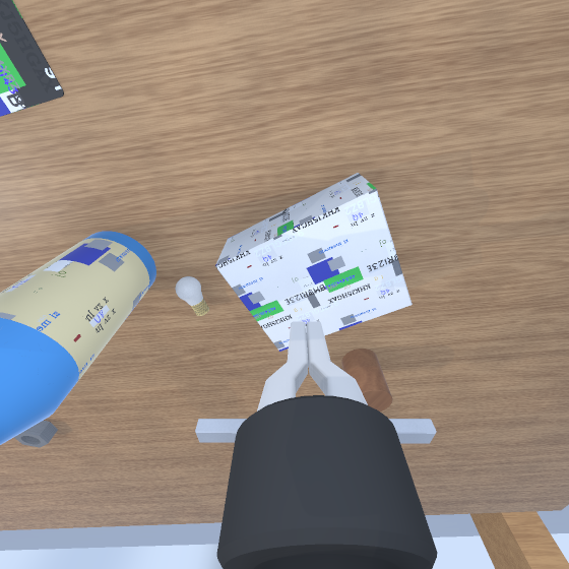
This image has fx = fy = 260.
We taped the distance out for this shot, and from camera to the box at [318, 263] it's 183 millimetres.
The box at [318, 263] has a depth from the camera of 183 millimetres.
